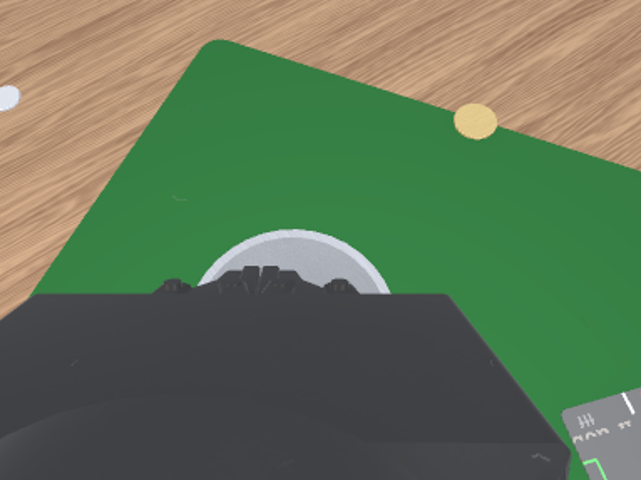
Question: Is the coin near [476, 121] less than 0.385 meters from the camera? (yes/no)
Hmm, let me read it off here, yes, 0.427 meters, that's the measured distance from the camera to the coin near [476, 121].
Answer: no

